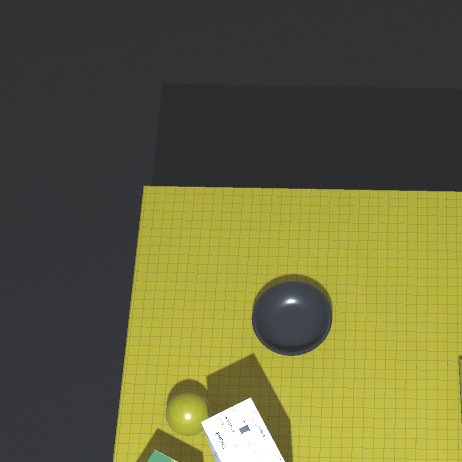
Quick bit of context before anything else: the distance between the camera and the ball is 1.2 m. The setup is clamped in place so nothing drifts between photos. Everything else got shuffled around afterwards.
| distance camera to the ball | 1.2 m. |
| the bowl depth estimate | 1.28 m. |
